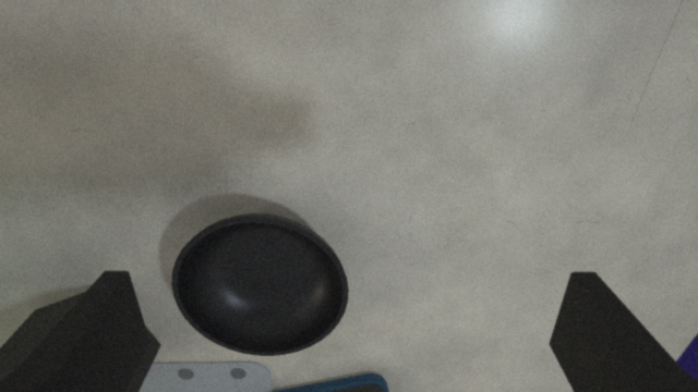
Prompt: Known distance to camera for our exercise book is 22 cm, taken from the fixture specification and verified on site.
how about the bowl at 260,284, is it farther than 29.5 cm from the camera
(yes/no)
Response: No.

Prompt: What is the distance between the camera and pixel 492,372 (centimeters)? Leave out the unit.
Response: 29.4

